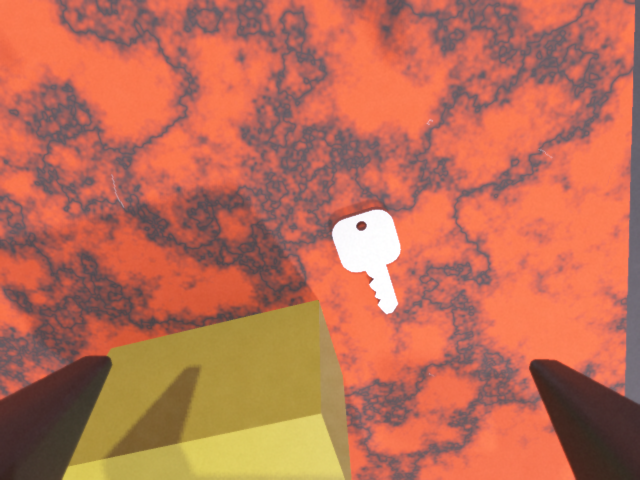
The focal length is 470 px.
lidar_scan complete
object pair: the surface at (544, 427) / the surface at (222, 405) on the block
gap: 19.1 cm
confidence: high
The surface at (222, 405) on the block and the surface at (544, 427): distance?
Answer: 19.1 cm.
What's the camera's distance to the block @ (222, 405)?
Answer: 17.7 cm.
